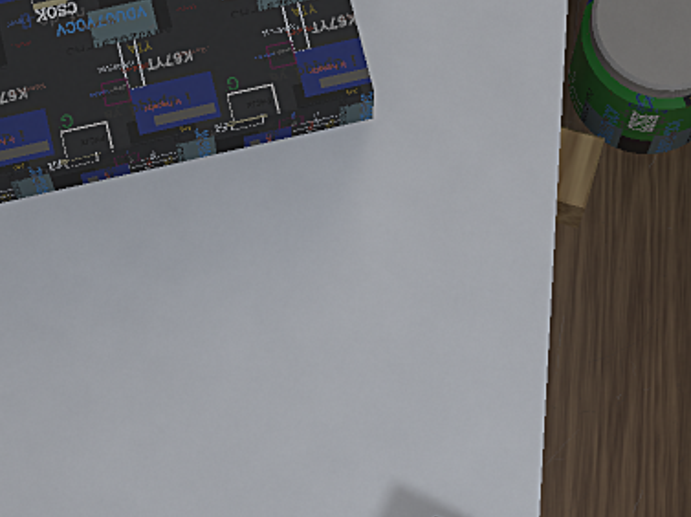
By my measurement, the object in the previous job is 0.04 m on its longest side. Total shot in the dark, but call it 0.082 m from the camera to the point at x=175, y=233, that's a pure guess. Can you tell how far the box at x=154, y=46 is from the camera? 1.065 m or so.
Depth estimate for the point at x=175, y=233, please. Depth: 1.081 m.
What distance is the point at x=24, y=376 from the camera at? I'd say 1.063 m.
